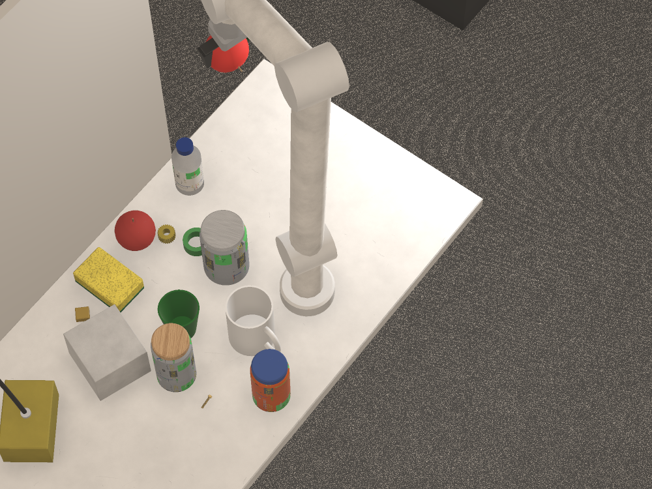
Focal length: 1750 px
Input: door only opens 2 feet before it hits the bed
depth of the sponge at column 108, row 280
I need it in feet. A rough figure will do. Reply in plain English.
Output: Along the camera's viewing axis, the sponge at column 108, row 280 is 10 feet out.
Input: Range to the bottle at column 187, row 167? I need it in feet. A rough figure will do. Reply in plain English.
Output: The bottle at column 187, row 167 is at a depth of 10 feet.
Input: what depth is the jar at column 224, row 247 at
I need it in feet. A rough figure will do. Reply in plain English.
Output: The camera sees the jar at column 224, row 247 at a depth of 10 feet.
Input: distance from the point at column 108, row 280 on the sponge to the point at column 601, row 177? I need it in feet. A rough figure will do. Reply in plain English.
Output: Measured point to point, the point at column 108, row 280 on the sponge and the point at column 601, row 177 are 5 feet apart.
